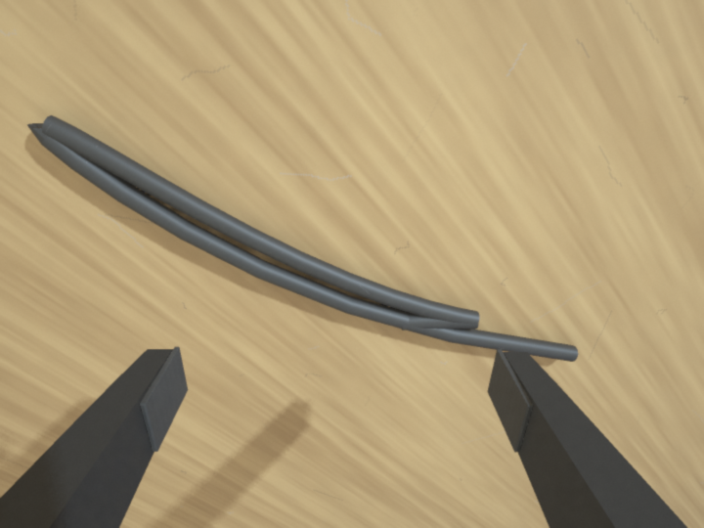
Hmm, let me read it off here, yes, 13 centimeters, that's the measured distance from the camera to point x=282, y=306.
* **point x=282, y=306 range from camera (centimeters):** 13
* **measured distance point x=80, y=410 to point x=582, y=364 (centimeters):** 19
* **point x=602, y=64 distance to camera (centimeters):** 10
